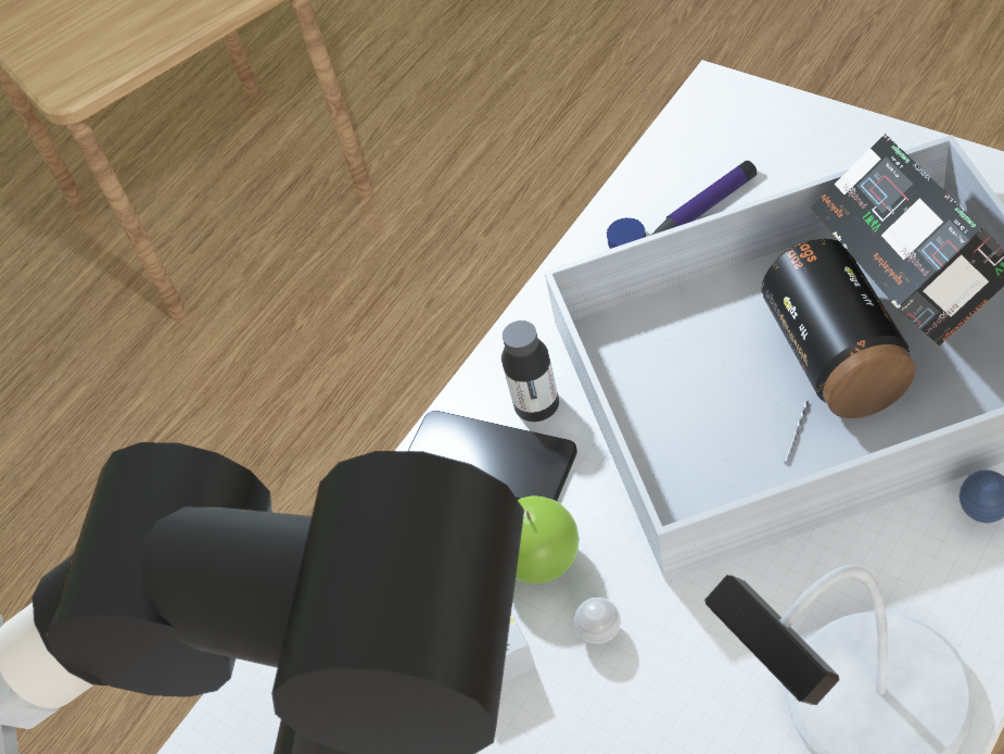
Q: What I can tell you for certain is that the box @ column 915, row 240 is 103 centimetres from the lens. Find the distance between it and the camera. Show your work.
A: Depth ≈ 103.0 cm, as given
There's nothing to calculate: the depth is 103.0 cm.
